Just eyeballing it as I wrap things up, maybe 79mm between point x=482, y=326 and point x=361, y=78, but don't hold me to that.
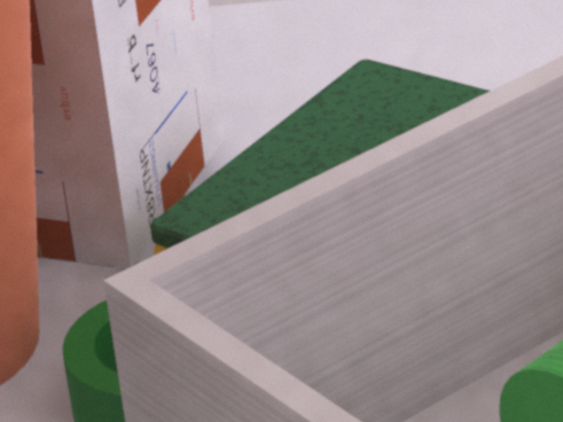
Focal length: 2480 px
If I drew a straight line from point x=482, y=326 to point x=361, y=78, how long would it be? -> ~107mm
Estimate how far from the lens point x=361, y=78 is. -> Depth: 678mm.
